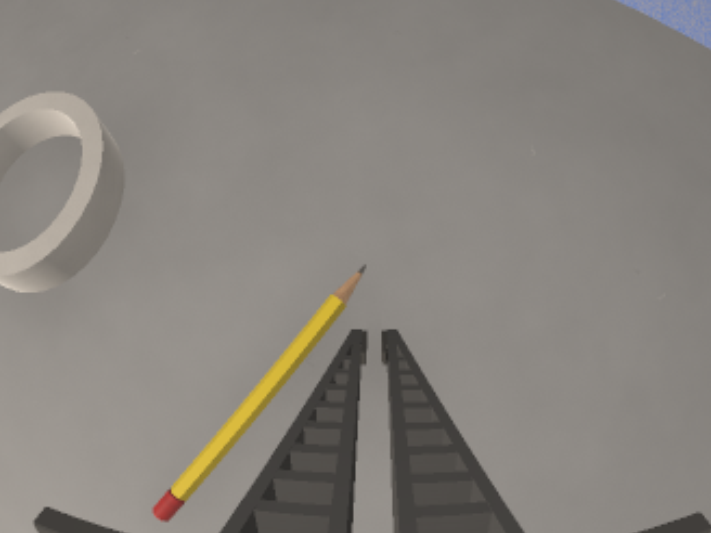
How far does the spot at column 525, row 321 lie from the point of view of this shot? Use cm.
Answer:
17.8 centimetres.
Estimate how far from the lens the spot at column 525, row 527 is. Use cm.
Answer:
15.3 centimetres.
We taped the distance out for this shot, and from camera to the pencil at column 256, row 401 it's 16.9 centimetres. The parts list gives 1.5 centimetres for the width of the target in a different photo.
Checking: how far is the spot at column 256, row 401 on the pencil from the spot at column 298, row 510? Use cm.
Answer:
9.1 centimetres.
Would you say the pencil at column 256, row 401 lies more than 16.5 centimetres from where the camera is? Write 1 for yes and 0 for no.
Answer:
1
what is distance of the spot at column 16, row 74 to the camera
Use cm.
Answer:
23.2 centimetres.
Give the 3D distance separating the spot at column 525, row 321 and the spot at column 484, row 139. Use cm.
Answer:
8.9 centimetres.
